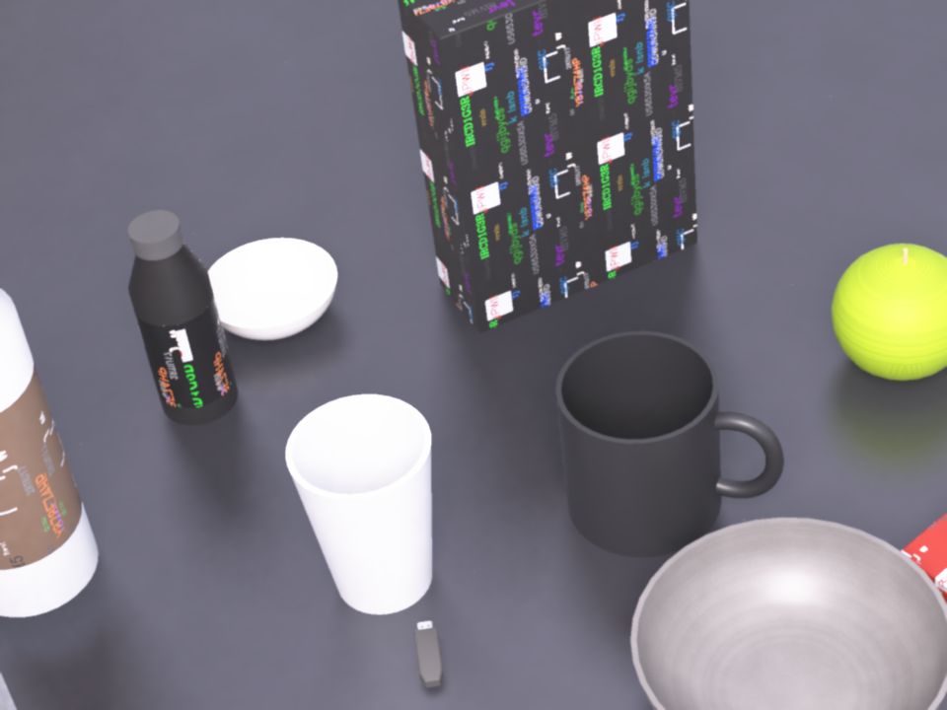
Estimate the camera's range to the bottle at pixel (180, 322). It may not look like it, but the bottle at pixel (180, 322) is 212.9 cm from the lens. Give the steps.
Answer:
Depth ≈ 212.9 cm (given)
There's nothing to calculate: the depth is 212.9 cm.
